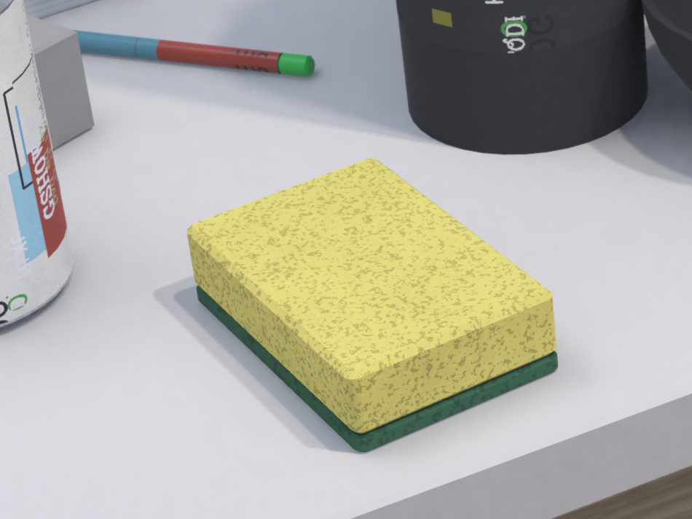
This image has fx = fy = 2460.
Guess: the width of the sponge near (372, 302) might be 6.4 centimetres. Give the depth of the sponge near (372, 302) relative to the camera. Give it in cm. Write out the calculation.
Real size ≈ 7.6 cm
Endpoints: (288, 386), (451, 215)
Size in the image = √((451 - 288)² + (386 - 215)²) = 236 px
Depth = focal length × real size / size in the image = 2460 × 7.6 / 236 = 79.2 cm
